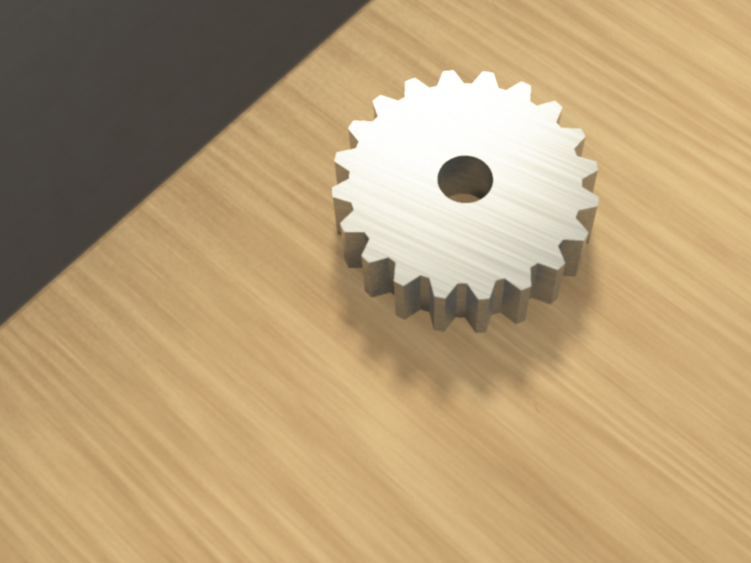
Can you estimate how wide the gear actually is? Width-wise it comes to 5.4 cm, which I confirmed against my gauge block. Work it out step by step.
Real size: about 5.4 cm (from the question)
There's nothing to calculate: the width is 5.4 cm.
